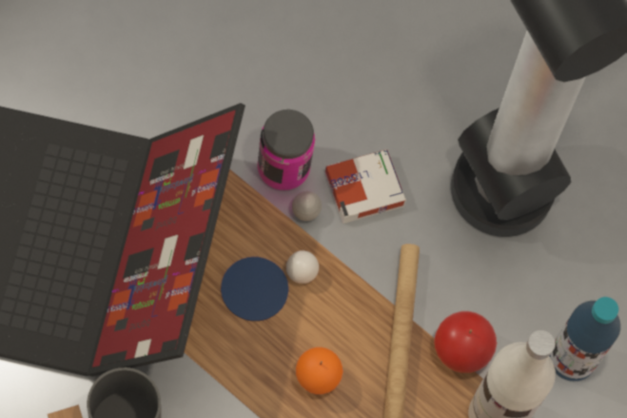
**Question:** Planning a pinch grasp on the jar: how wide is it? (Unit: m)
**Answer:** Measured across, the jar comes to 0.07 m.

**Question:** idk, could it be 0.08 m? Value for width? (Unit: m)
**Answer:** Measured across, the jar comes to 0.07 m.

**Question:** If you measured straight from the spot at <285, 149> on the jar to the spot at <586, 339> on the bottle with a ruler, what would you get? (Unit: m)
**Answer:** The straight-line distance between the spot at <285, 149> on the jar and the spot at <586, 339> on the bottle is 0.45 m.

